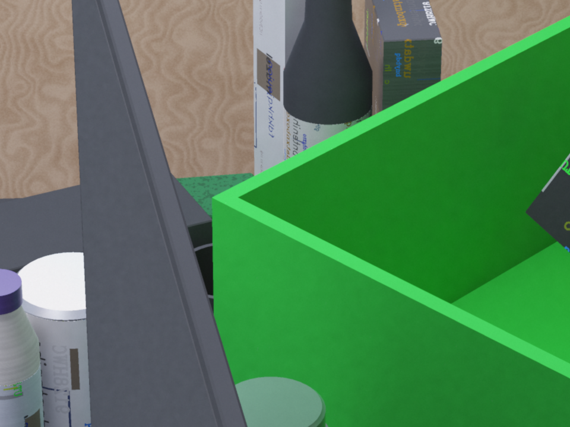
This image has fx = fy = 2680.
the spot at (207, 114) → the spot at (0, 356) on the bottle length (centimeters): 68.2
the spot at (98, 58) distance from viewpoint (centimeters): 119.8
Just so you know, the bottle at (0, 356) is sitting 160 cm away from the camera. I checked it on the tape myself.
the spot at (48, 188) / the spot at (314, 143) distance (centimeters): 52.1
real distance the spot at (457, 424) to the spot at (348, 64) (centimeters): 35.3
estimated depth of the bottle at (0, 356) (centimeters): 160
